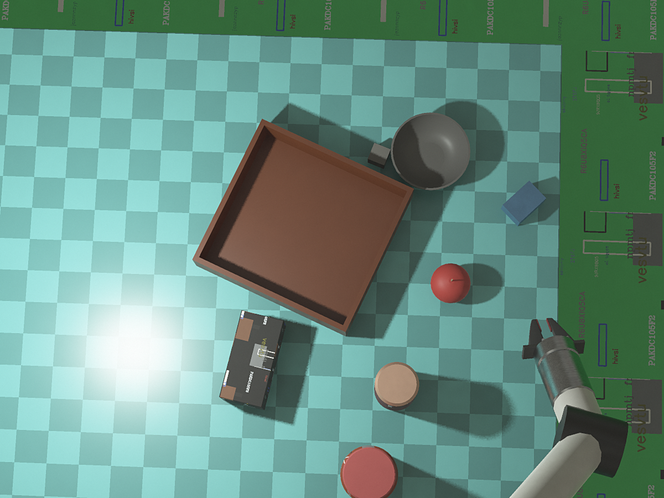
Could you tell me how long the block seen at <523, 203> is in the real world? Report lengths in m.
0.06 meters end to end.
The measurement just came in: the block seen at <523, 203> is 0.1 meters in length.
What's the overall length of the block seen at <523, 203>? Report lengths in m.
0.1 meters end to end.
